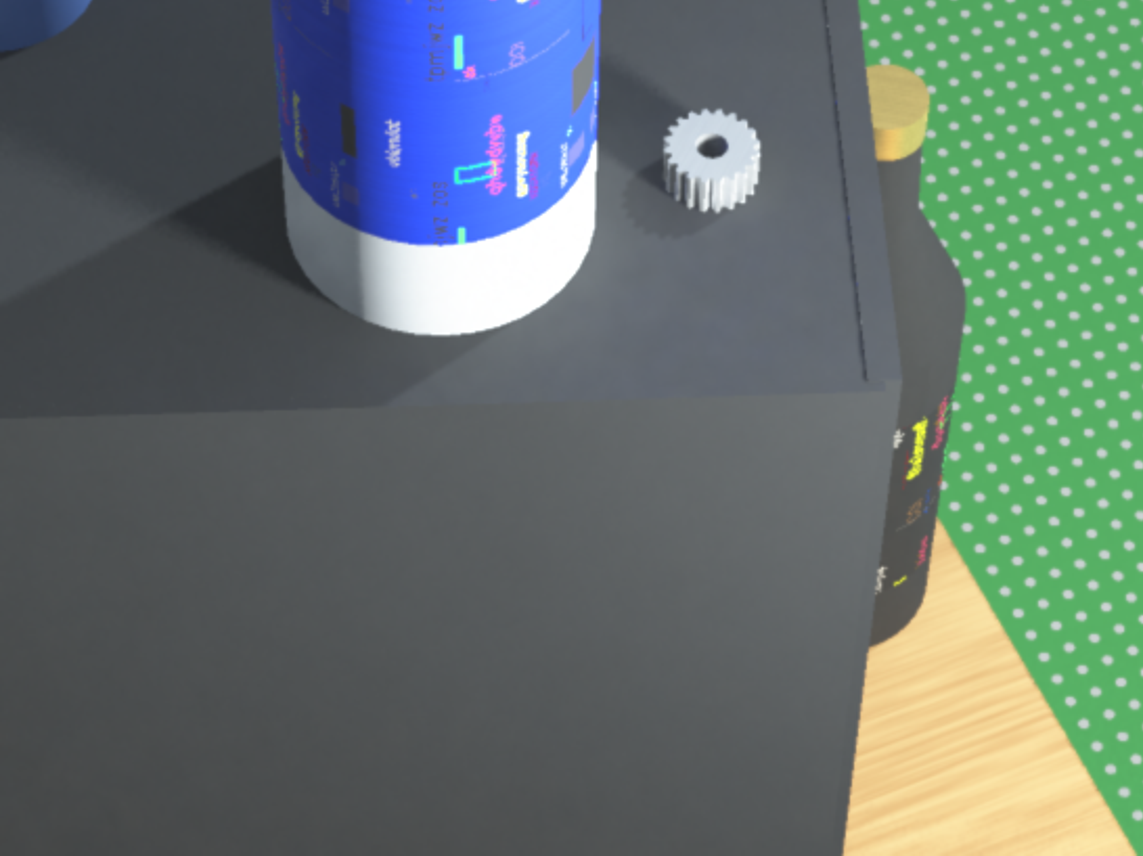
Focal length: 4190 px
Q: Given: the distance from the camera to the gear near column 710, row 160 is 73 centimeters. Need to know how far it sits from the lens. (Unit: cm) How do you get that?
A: Distance from the camera ≈ 73.0 cm, as given
So the depth is 73.0 cm.
